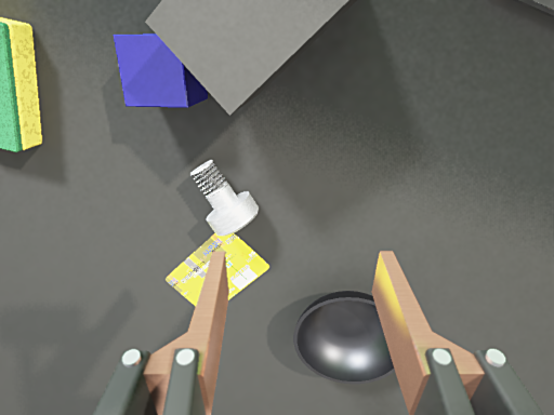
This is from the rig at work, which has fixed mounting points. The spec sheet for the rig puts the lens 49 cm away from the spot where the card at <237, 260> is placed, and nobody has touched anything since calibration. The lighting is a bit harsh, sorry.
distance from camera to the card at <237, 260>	49 cm
